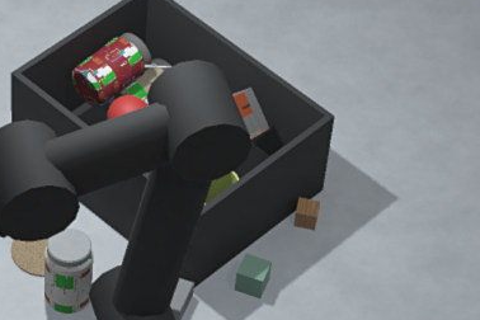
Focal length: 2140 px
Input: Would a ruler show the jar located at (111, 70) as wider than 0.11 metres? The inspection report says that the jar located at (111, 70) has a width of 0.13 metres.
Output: Yes
